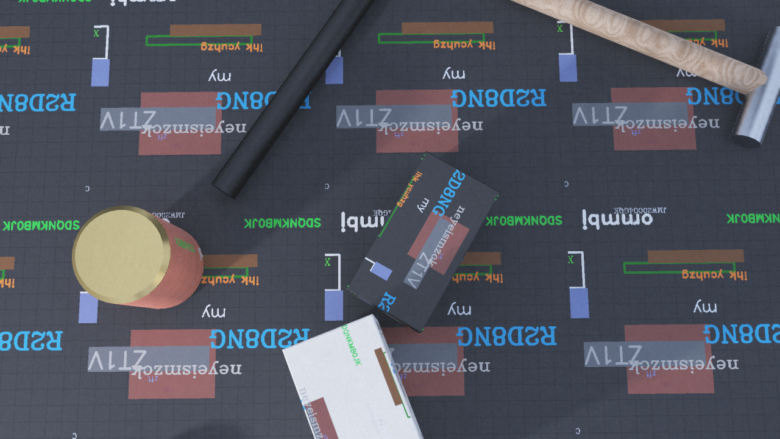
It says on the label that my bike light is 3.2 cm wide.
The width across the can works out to 7.2 cm.
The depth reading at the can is 56 cm.
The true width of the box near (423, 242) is 6.8 cm.
